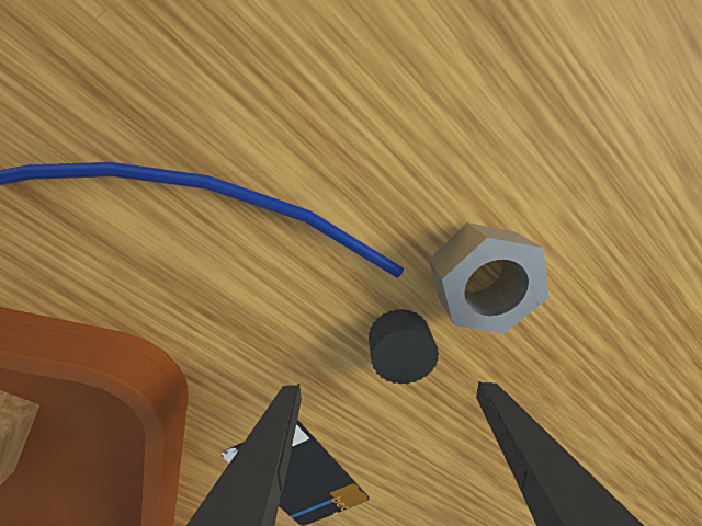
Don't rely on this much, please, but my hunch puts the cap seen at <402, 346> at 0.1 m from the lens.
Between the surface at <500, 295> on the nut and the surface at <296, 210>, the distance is 0.09 m.
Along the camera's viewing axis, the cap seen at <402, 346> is 0.14 m out.
